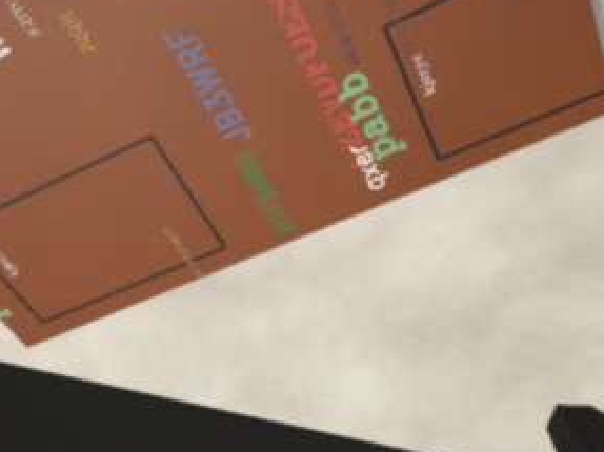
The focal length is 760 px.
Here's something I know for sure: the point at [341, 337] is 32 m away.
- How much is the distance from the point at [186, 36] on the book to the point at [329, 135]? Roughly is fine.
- 6 centimetres
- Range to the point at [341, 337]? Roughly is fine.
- 32 m can't be right. It looks like about 32 centimetres.
